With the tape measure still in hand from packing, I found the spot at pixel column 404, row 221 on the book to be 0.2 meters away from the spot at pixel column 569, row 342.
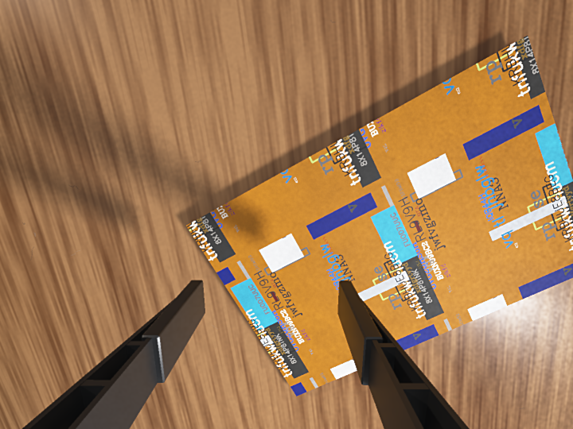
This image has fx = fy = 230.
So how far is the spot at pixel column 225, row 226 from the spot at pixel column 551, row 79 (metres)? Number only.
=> 0.262
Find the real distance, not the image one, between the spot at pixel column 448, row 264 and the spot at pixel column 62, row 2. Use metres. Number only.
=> 0.345
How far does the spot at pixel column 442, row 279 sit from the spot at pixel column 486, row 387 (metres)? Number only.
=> 0.133
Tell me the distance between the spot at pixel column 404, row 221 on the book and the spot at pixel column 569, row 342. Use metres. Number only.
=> 0.2
